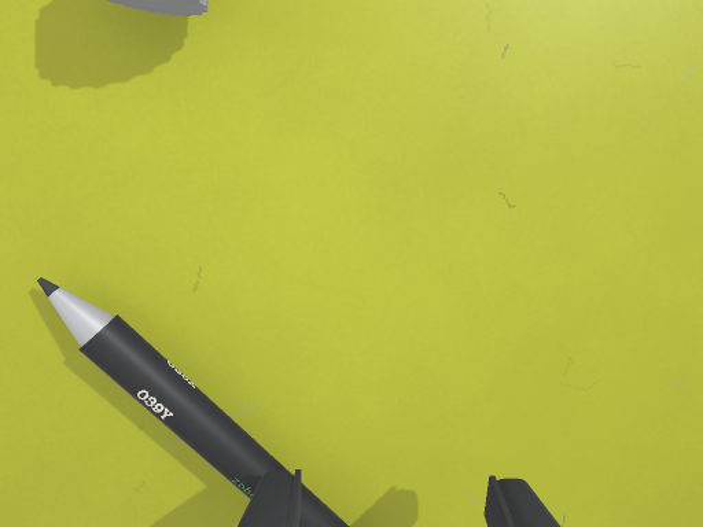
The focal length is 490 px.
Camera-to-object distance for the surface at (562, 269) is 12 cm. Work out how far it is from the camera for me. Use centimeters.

12 centimeters

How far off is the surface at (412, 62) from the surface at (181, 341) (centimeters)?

about 8 centimeters

